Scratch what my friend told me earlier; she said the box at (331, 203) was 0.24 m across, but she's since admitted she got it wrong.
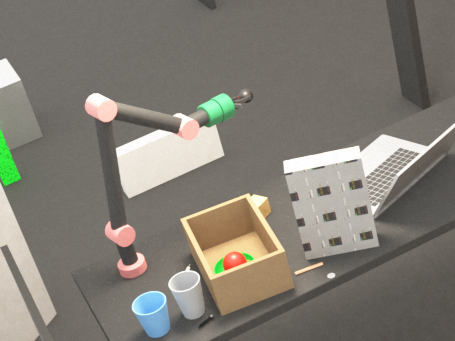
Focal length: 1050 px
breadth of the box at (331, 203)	0.19 m.
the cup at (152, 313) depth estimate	2.6 m.
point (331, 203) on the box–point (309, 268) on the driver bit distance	0.19 m.
